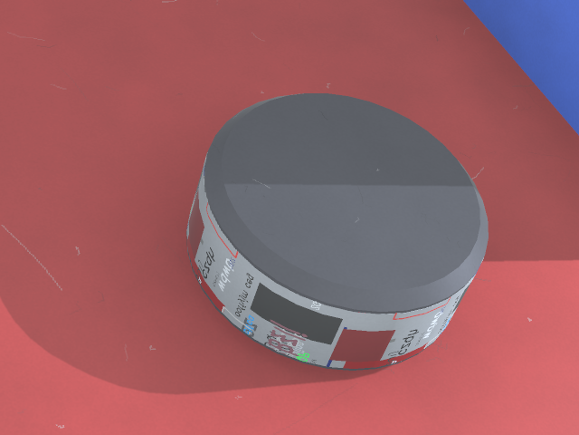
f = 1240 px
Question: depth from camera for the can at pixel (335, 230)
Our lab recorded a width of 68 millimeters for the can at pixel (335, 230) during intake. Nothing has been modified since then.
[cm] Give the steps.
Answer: True span = 6.8 cm (from the question)
Edges: (204, 166), (463, 296)
Apparent span = √((463 − 204)² + (296 − 166)²) = 290 px
Depth = focal length × true span ÷ apparent span = 1240 × 6.8 ÷ 290 = 29.1 cm
